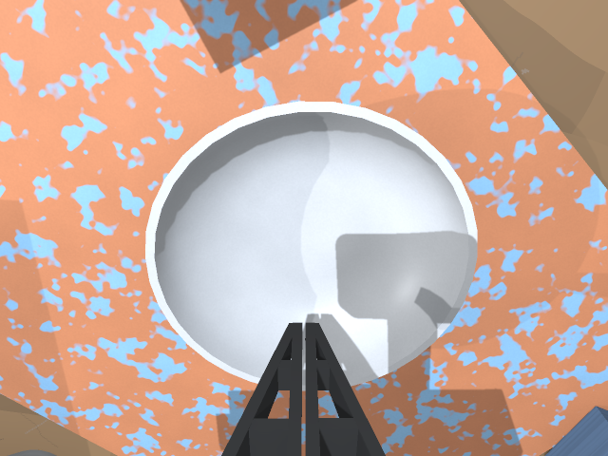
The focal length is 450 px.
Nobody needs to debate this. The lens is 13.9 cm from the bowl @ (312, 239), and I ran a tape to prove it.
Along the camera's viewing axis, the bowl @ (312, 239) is 13.9 cm out.
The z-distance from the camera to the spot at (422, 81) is 12.2 cm.
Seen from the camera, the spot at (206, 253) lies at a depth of 13.5 cm.
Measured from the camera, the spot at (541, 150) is 13 cm away.
